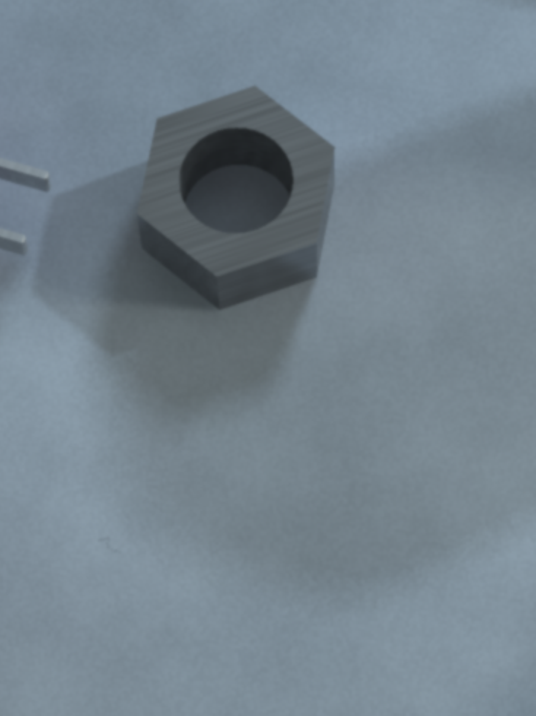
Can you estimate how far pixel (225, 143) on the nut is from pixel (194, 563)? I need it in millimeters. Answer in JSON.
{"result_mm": 76}
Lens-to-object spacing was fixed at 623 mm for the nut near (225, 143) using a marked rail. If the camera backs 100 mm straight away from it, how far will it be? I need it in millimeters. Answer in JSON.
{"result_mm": 723}
